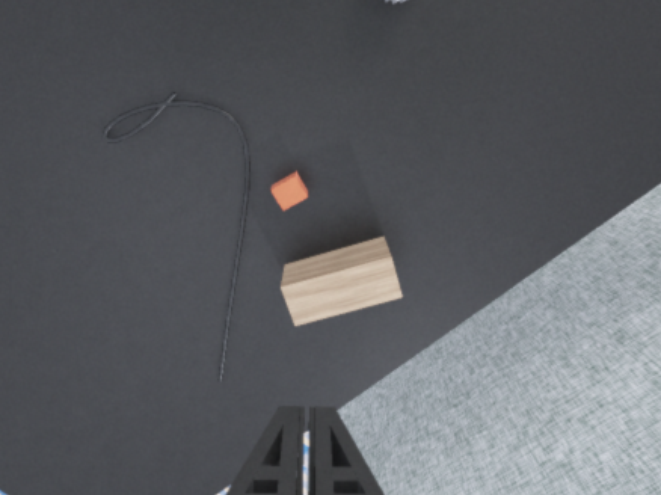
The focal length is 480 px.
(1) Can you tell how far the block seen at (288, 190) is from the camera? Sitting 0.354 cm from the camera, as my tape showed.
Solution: About 0.354 metres, going by the photo. Is 0.354 cm a typo?
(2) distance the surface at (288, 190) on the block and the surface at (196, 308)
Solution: 0.137 metres.
